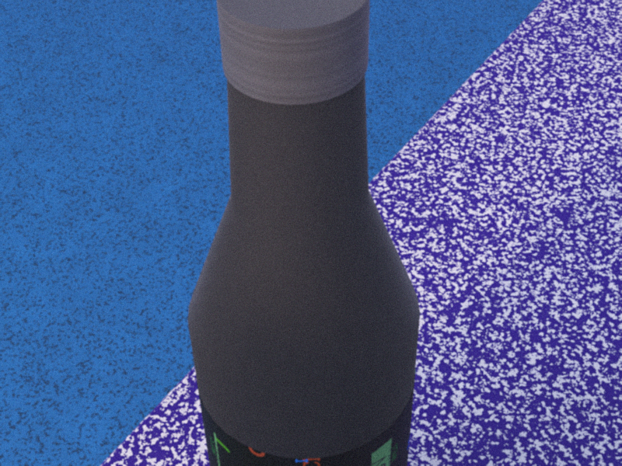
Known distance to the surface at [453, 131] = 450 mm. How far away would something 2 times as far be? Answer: That comes to 900 mm.
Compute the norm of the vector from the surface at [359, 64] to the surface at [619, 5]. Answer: It comes to 405 mm.
